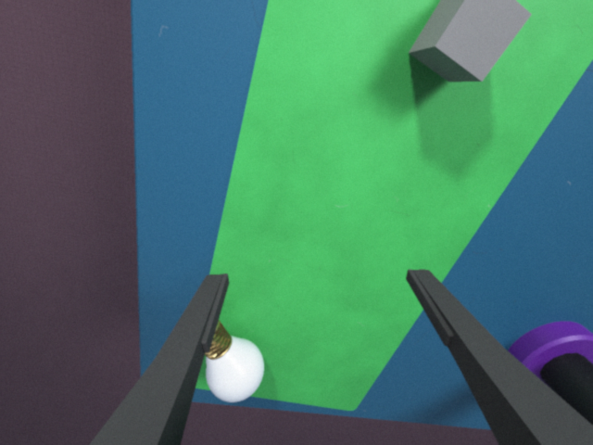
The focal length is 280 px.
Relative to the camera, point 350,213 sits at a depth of 0.222 m.
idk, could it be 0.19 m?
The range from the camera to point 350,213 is 0.222 m.
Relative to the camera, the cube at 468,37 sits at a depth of 0.142 m.
